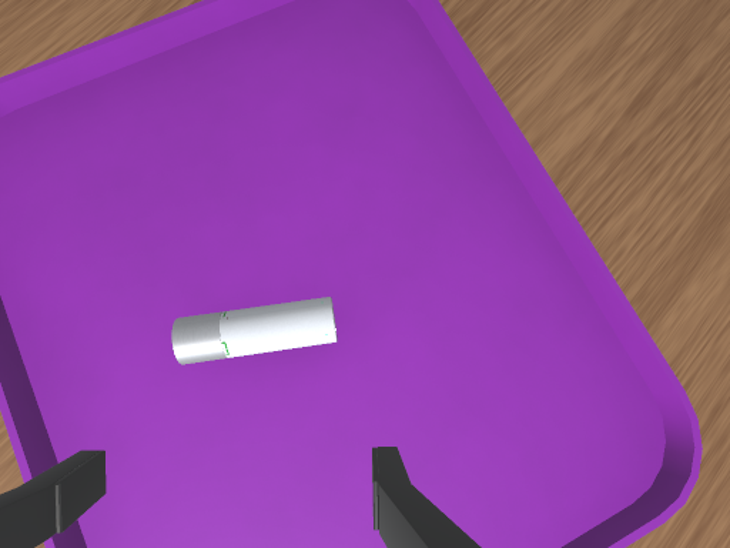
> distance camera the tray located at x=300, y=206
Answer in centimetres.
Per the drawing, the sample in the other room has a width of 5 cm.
About 23.1 cm.
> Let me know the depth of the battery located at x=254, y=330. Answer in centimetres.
About 19.6 cm.
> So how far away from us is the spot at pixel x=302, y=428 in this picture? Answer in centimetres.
About 20.7 cm.
